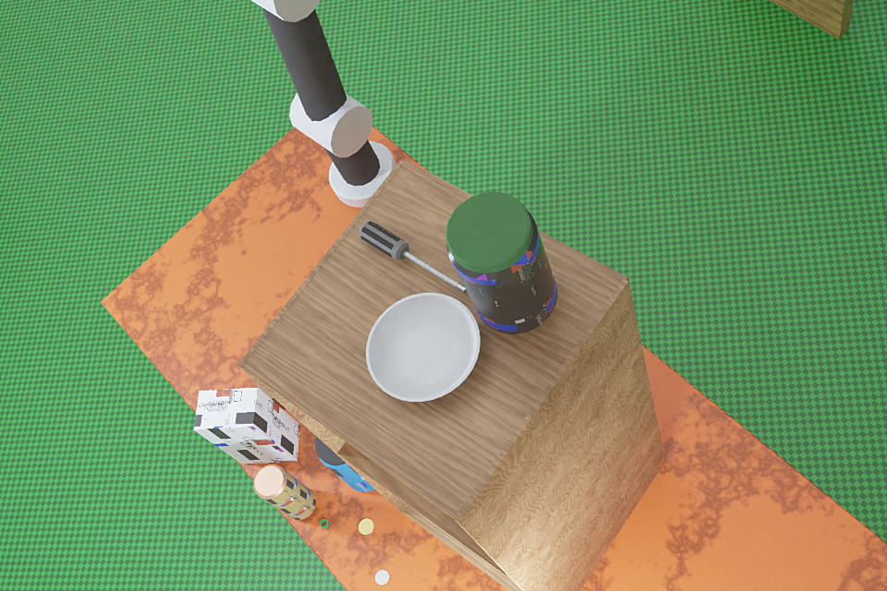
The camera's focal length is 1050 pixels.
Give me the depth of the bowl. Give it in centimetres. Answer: 104.9 cm.
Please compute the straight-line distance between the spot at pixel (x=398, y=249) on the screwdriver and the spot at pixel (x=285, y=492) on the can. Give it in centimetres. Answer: 61.1 cm.
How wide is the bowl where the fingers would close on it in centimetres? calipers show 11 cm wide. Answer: 11 cm.
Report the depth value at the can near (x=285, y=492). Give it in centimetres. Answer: 149.8 cm.
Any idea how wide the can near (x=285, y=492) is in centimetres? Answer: 4.9 cm.
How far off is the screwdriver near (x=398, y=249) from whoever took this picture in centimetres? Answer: 104.6 cm.
